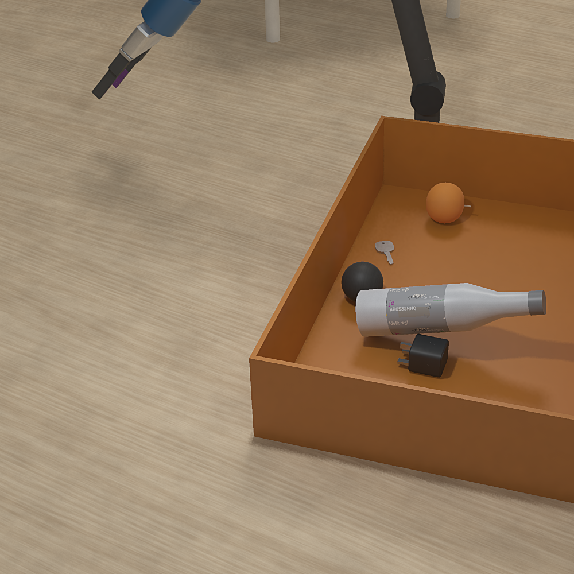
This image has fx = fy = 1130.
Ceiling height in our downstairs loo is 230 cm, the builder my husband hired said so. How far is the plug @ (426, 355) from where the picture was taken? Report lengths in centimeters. The depth is 139.2 centimetres.
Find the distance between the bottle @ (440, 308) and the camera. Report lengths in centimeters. Roughly 138.9 centimetres.
